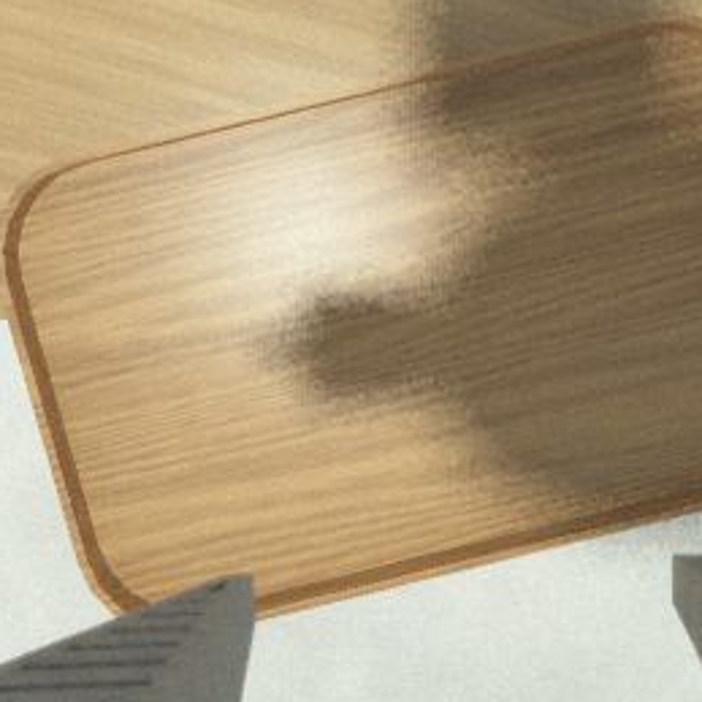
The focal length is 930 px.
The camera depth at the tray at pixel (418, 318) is 345 millimeters.
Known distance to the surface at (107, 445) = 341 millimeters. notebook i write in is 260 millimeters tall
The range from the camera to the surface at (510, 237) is 324 millimeters.
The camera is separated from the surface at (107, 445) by 341 millimeters.
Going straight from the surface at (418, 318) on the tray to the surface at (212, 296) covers 73 millimeters.
